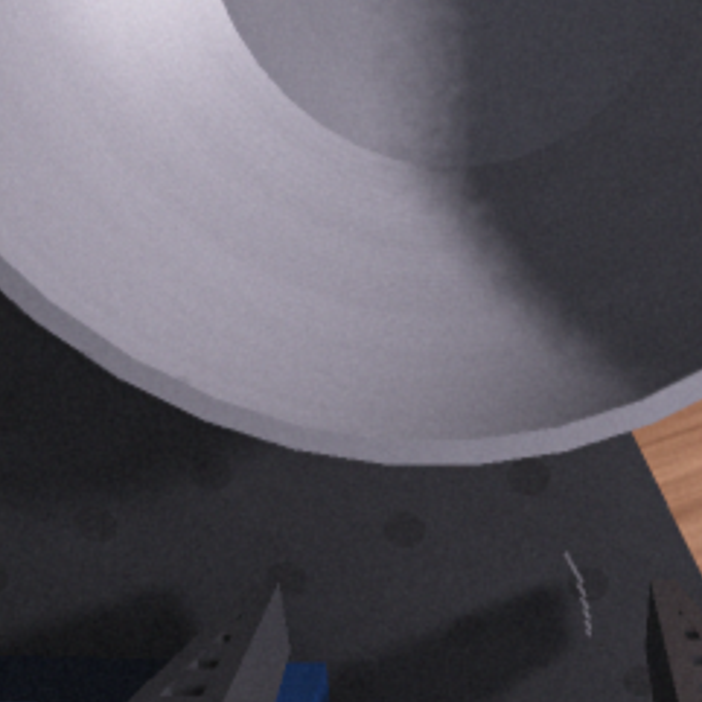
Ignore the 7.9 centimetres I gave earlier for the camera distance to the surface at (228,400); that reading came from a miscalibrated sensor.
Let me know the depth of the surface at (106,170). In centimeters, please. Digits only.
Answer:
11.1
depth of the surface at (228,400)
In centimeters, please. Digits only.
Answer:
9.8
